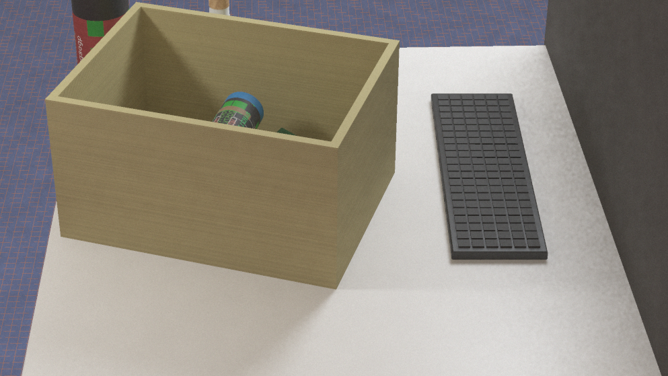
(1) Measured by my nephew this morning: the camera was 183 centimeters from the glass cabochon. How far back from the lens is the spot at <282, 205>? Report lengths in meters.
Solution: 1.91 meters.
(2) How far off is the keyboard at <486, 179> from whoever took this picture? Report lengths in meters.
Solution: 2.16 meters.
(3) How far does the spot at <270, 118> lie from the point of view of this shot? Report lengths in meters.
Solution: 2.2 meters.
